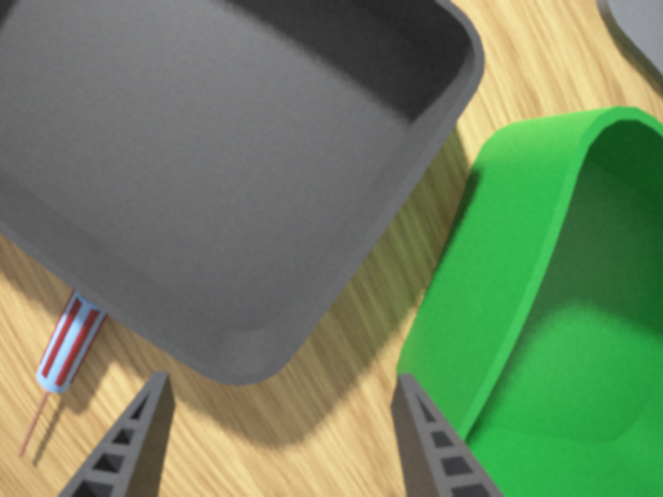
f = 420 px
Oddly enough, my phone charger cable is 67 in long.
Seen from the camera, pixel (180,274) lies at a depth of 8.2 in.
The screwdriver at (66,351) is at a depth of 7.5 in.
